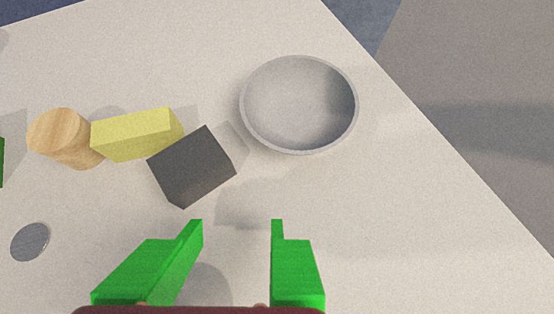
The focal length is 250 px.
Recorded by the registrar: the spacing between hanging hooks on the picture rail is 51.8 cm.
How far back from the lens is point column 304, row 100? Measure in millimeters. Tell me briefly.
Somewhere near 206 mm.
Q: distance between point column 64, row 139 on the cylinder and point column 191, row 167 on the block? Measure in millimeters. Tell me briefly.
Roughly 88 mm in a straight line.
